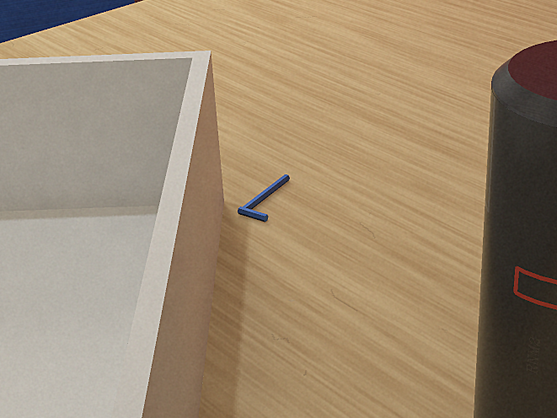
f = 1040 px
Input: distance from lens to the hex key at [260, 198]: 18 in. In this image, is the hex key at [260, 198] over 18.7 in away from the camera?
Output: No
